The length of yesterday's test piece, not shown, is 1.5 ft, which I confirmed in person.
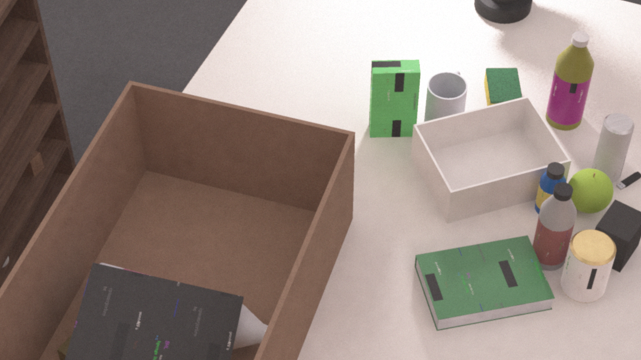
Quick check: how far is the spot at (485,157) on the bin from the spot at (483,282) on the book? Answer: I'd say 1 ft.
